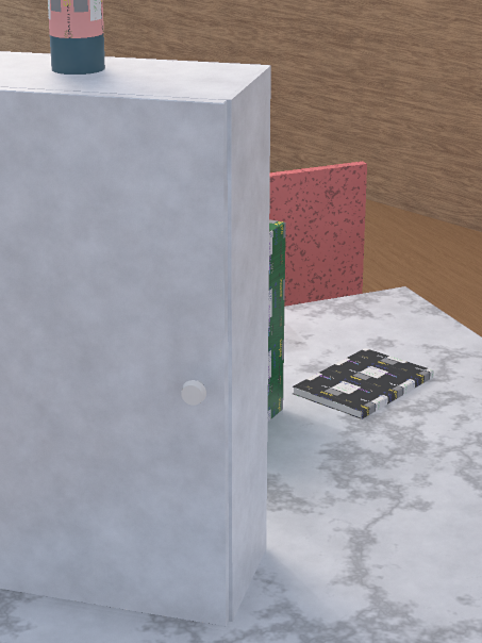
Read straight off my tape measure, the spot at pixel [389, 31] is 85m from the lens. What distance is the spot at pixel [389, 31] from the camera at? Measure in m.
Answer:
About 5.02m, going by the photo. Is 85m a typo?
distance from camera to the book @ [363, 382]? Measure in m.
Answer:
around 2.19m
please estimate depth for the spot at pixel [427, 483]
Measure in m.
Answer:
around 1.91m
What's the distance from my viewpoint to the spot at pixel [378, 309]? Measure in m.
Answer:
around 2.51m
